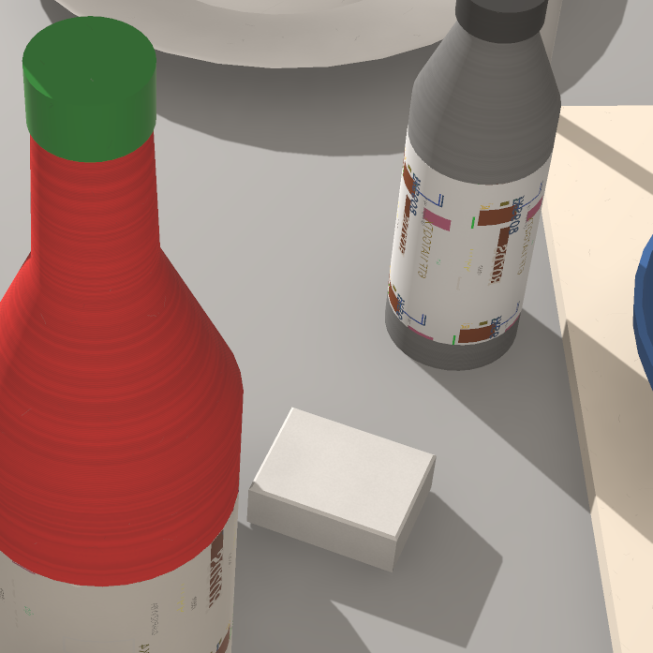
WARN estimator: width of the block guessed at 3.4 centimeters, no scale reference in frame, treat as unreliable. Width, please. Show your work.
Depth ~ 76.4 cm
Edge pixels: (263, 461), (418, 515)
Span in the image = sqrt((418 - 263)**2 + (515 - 461)**2) = 164 px
Focal length ~ 2150 px
Real span = depth * span in the image / focal length = 76.4 * 164 / 2150 = 5.8 cm
